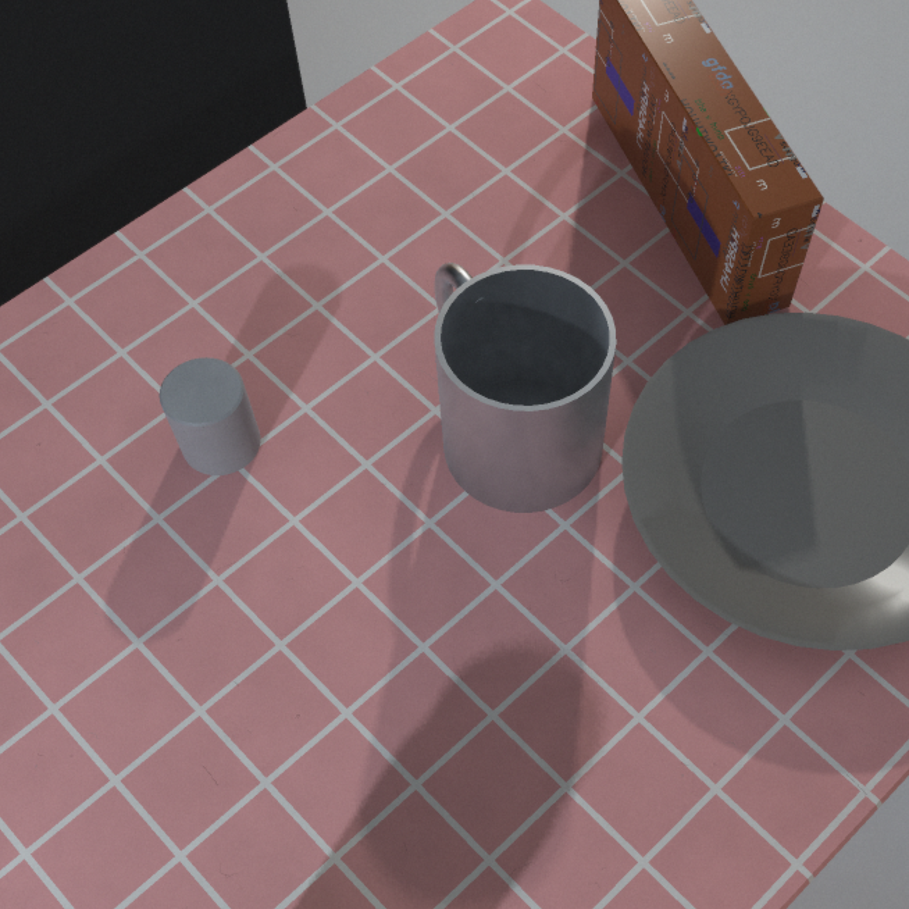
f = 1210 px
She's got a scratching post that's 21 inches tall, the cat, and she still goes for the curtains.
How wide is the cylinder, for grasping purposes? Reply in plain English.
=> Width-wise, the cylinder comes in at 1.6 inches.
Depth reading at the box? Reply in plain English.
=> Seen from the camera, the box lies at a depth of 24.7 inches.
